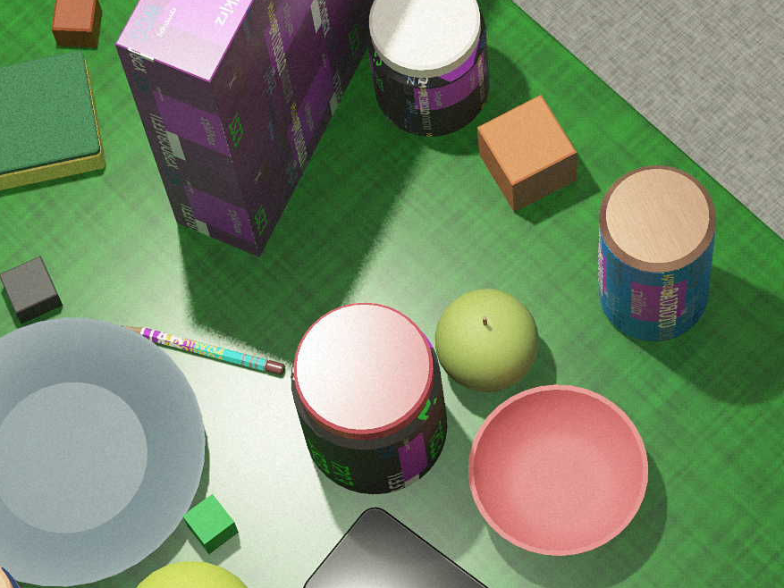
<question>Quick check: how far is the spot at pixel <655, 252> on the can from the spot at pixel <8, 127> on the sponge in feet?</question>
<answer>The segment joining the spot at pixel <655, 252> on the can and the spot at pixel <8, 127> on the sponge has a length of 1.4 feet.</answer>
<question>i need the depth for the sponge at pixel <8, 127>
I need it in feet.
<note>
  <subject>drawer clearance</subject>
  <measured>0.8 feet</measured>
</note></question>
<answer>The camera is separated from the sponge at pixel <8, 127> by 5.9 feet.</answer>
